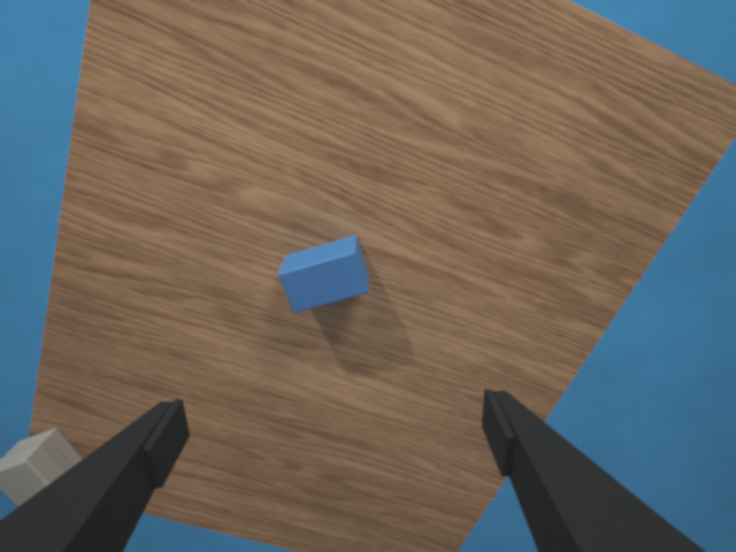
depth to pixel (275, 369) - 0.276 meters
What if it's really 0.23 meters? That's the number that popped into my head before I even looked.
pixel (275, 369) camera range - 0.276 meters
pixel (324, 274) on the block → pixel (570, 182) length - 0.143 meters
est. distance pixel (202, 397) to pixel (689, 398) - 0.325 meters
